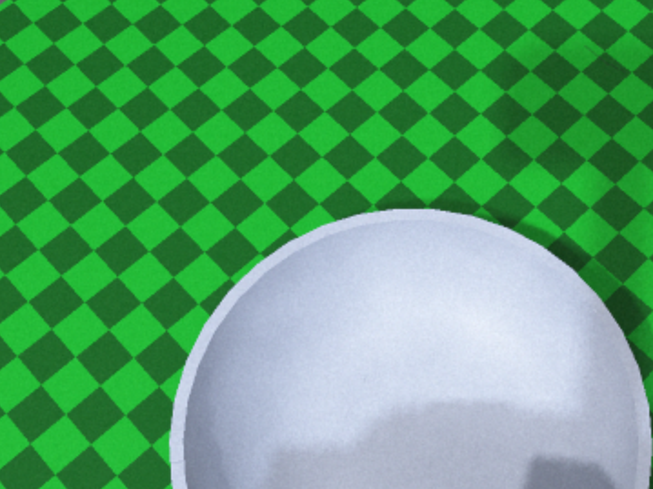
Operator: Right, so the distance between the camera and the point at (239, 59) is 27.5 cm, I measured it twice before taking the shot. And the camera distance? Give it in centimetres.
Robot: 27.5
